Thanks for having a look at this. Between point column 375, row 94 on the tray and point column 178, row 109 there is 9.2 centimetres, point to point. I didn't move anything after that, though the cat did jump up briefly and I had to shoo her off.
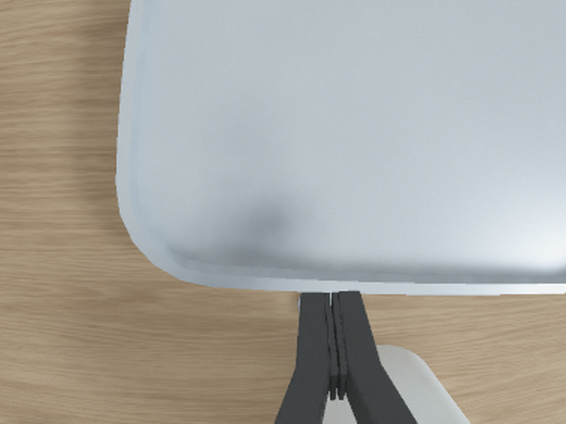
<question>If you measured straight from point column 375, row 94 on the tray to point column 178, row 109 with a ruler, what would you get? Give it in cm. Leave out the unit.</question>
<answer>9.2</answer>
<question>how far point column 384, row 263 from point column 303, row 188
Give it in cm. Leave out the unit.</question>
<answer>5.7</answer>
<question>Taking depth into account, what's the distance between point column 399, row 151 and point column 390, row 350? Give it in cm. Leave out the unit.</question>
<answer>10.6</answer>
